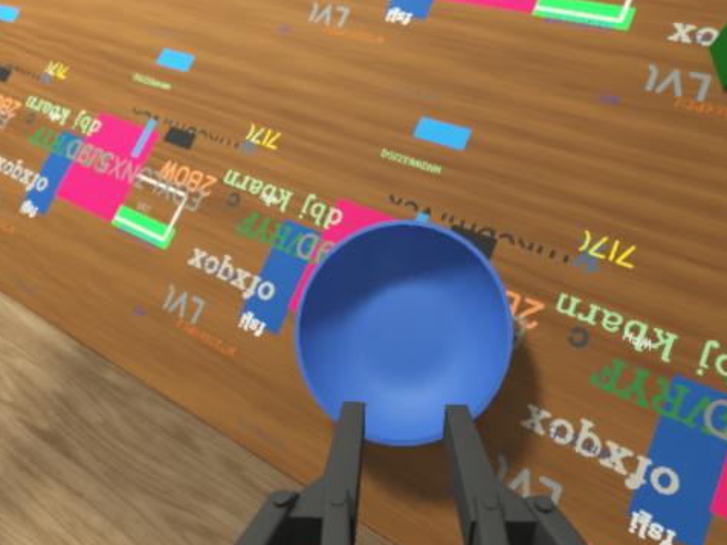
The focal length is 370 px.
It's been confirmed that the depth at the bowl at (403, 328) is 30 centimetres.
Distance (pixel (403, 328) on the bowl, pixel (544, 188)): 16.3 centimetres.
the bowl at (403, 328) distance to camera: 30 centimetres.
